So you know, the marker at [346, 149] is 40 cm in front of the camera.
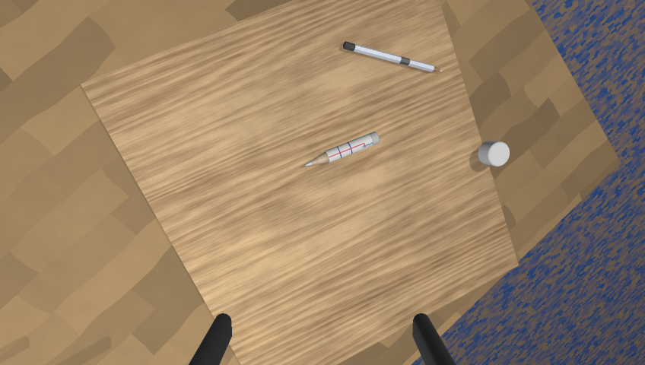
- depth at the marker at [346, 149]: 40 cm.
